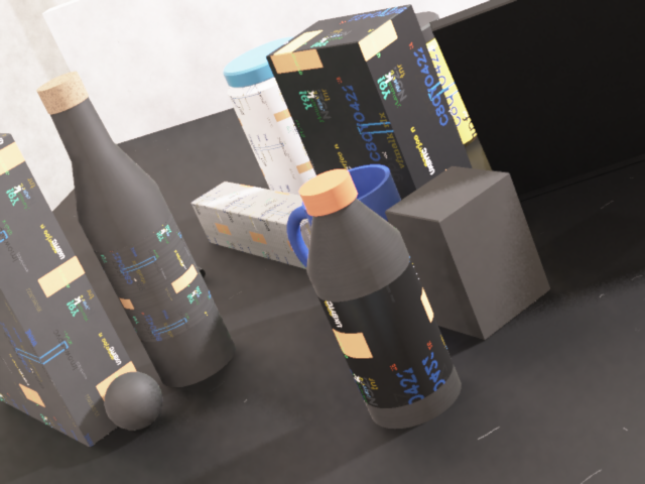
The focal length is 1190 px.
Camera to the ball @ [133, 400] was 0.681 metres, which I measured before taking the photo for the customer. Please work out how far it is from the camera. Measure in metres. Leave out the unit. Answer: 0.681
